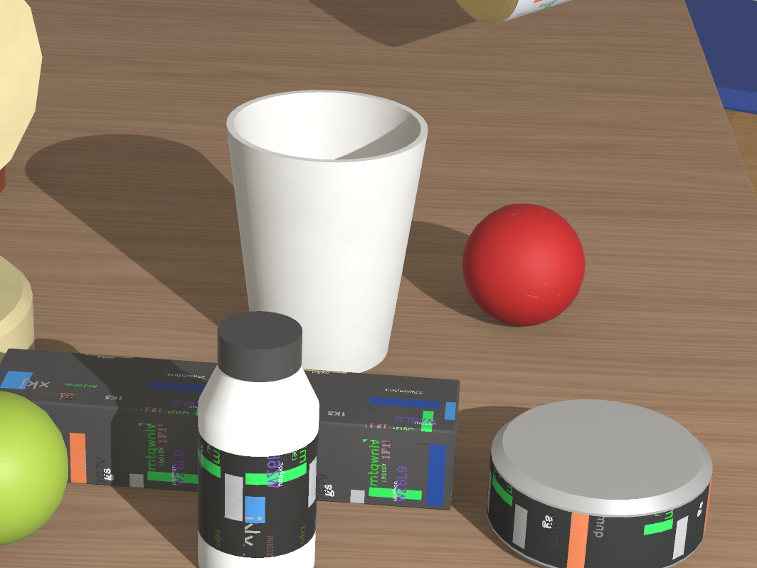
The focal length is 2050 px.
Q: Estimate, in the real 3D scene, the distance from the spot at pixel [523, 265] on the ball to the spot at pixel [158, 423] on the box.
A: 204 mm
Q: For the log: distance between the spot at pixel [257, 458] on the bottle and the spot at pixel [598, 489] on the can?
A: 128 mm
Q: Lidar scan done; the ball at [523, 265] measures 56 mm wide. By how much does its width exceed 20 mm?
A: 36 mm
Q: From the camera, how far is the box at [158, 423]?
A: 795 mm
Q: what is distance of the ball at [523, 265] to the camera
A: 921 mm
